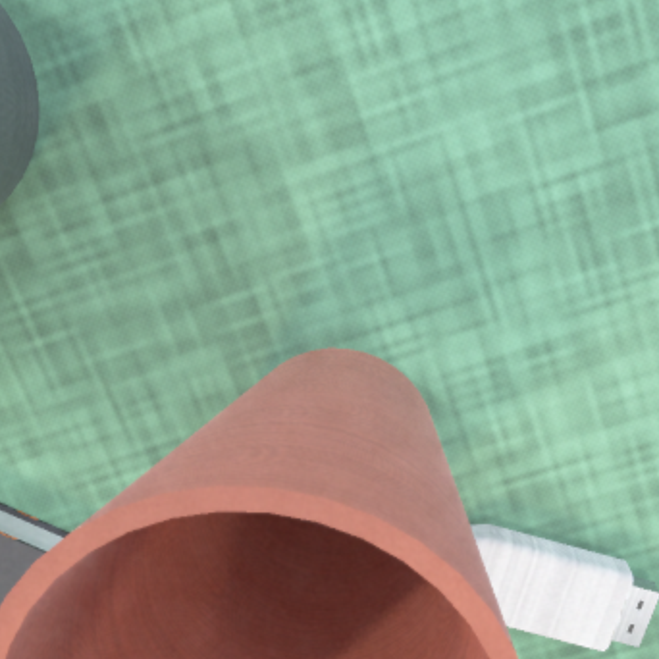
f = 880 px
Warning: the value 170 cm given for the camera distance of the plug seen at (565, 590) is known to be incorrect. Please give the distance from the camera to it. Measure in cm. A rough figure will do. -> Approx. 20 cm
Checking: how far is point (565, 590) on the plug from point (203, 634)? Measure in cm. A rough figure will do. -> Approx. 9 cm
